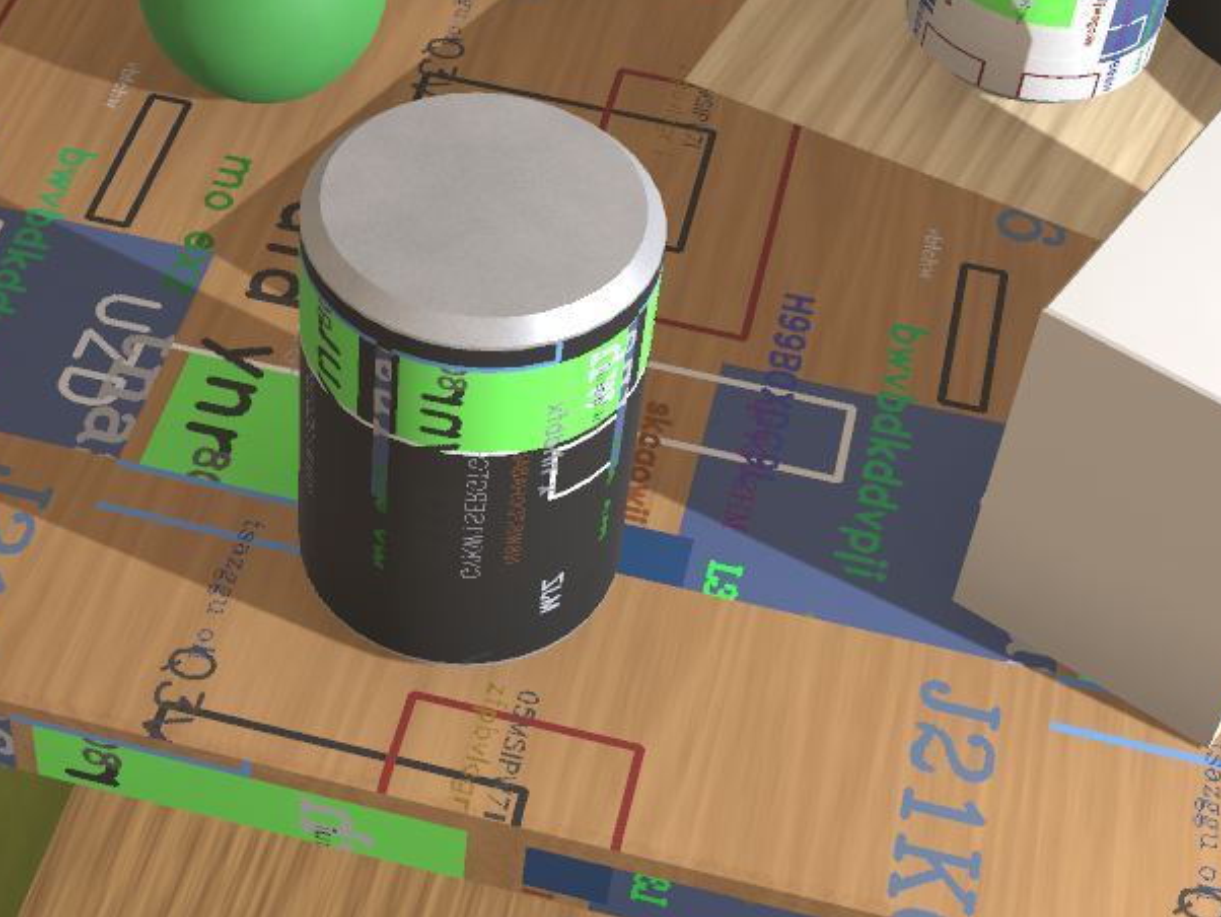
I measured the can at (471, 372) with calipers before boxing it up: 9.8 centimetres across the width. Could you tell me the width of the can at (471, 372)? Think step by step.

Real span ≈ 9.8 cm (given)
No estimate is needed, so the answer is 9.8 cm.
